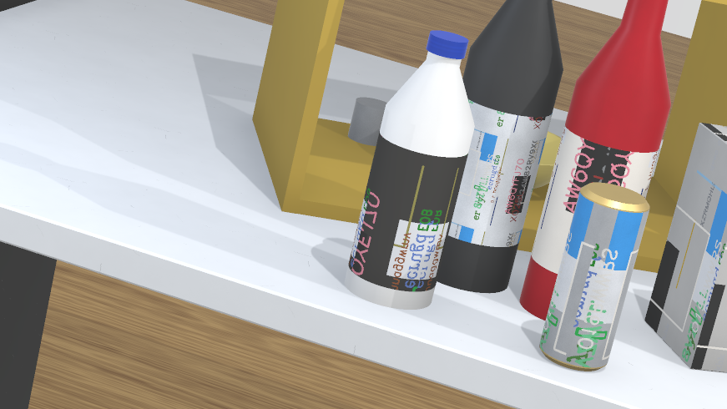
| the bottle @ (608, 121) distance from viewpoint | 1.62 metres |
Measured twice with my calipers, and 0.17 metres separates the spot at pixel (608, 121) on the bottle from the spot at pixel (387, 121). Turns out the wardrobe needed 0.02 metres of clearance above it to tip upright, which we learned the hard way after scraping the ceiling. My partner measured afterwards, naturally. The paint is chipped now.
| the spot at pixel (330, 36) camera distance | 1.73 metres |
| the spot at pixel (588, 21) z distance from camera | 6.13 metres |
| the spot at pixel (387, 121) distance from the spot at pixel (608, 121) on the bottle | 0.17 metres |
